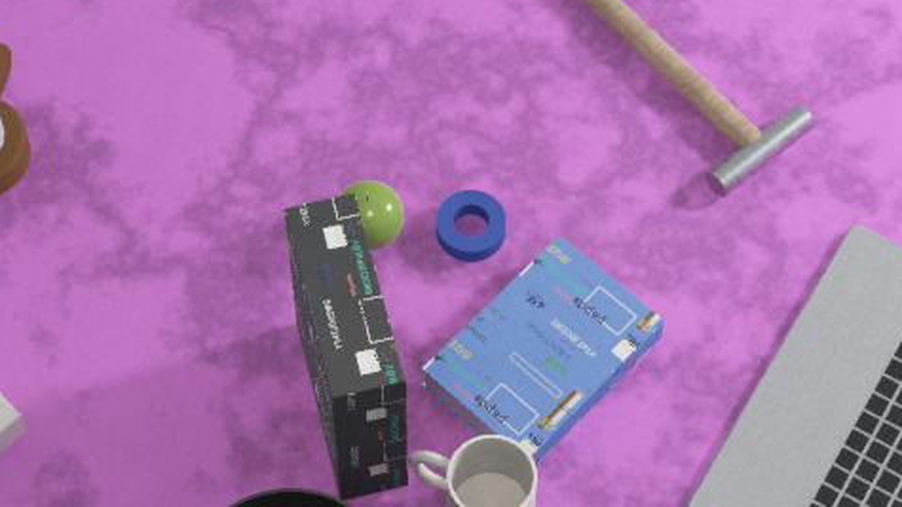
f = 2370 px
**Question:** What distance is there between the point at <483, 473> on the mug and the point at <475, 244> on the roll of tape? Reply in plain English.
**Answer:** Straight-line distance, the point at <483, 473> on the mug to the point at <475, 244> on the roll of tape: 0.21m.

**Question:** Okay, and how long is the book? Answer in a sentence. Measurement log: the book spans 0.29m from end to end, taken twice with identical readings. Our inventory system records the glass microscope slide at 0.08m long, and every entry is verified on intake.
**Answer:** The longest visible dimension of the book is 0.29m.

